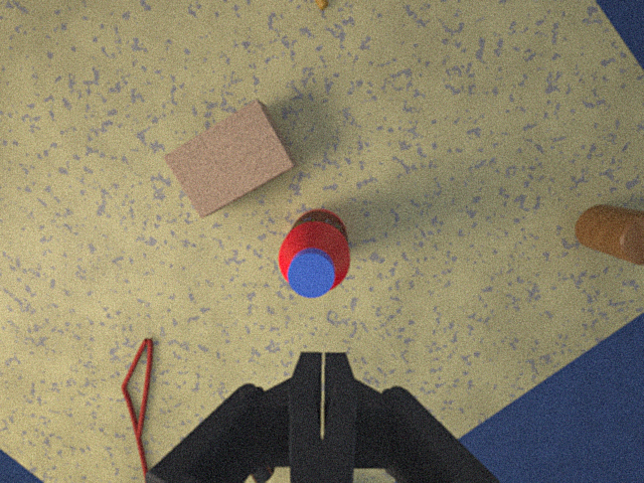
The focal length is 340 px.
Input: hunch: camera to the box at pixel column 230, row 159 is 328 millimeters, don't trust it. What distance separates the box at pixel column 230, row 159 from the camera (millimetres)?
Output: about 281 millimeters
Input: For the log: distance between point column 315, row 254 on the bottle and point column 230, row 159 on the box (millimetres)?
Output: about 123 millimeters
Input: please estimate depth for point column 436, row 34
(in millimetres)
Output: about 287 millimeters
